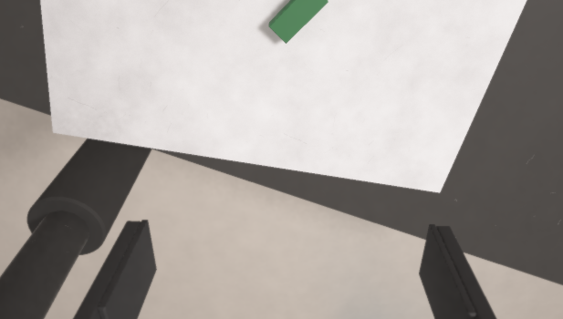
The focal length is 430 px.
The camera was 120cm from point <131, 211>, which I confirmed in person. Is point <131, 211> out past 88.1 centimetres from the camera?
yes
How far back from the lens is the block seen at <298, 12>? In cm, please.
29.3 centimetres
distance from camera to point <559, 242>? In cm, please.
41.8 centimetres
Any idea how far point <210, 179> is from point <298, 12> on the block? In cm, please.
88.7 centimetres
